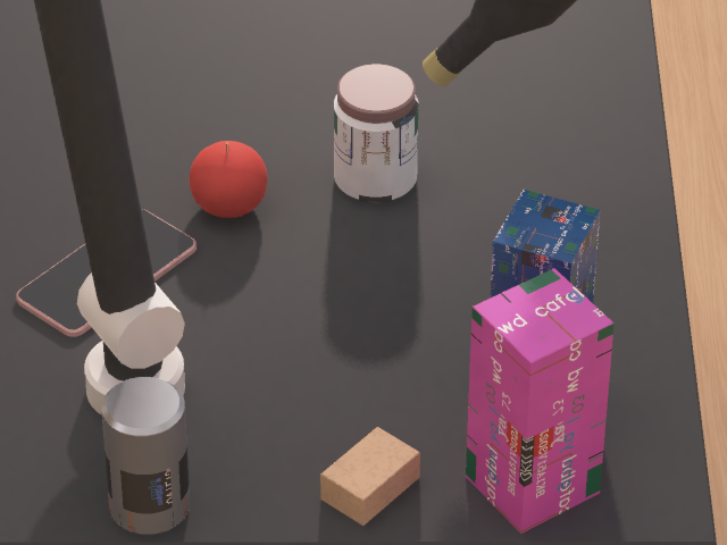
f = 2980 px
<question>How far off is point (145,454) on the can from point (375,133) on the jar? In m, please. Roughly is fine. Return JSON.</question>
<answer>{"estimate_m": 0.4}</answer>
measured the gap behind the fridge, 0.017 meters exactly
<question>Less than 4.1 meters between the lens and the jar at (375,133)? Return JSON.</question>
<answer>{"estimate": true}</answer>
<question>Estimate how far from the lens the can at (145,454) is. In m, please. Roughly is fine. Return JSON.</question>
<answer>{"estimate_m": 2.4}</answer>
